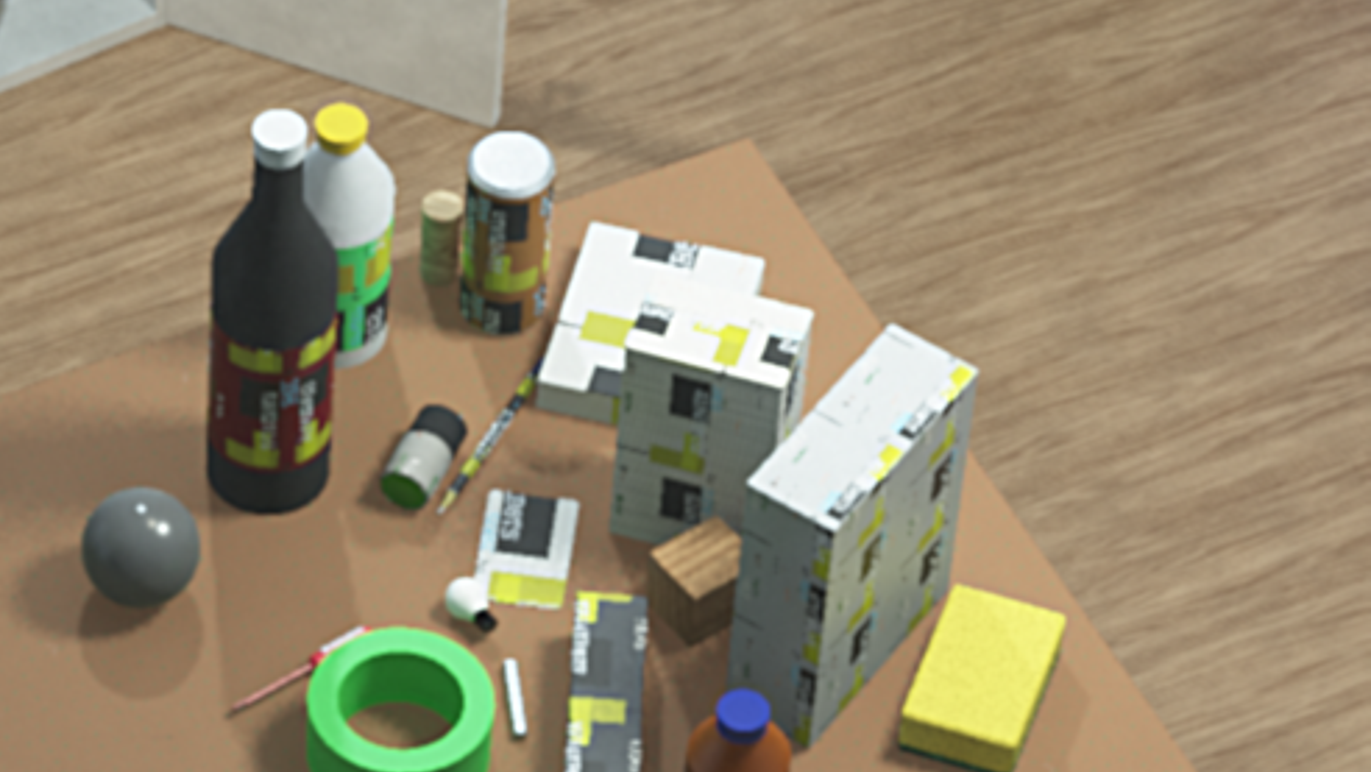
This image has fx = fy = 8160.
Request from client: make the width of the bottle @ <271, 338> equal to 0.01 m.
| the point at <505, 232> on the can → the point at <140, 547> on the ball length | 0.32 m |
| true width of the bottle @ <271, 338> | 0.07 m |
